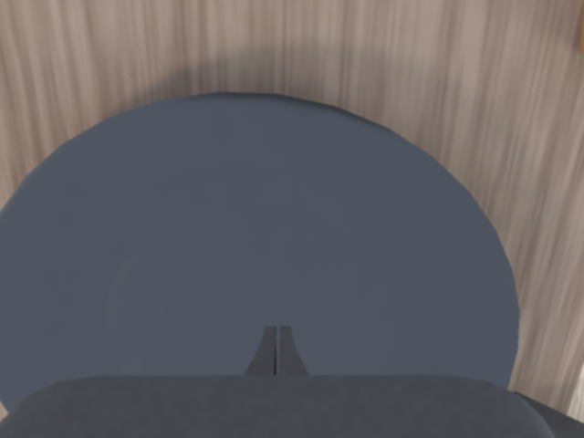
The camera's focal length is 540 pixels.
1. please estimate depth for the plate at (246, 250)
26 cm or so.
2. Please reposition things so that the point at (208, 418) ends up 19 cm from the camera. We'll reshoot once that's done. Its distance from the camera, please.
Around 9 cm.
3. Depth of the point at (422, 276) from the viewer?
26 cm.
